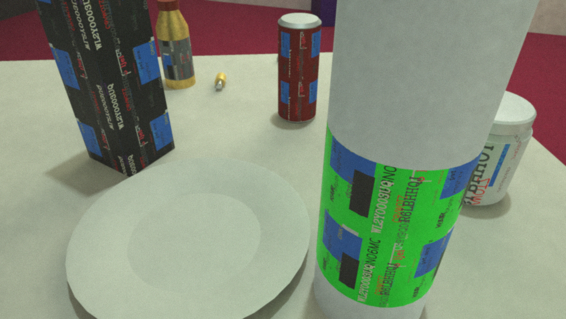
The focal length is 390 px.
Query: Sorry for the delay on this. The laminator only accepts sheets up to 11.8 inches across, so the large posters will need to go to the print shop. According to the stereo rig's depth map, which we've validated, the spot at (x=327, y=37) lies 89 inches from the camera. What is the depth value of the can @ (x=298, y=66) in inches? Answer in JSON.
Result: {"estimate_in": 15.2}
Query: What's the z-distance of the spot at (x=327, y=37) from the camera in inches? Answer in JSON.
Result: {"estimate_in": 89}
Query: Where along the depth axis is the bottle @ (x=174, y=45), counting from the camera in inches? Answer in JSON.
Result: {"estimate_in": 18.3}
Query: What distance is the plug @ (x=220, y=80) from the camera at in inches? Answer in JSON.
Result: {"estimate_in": 19.5}
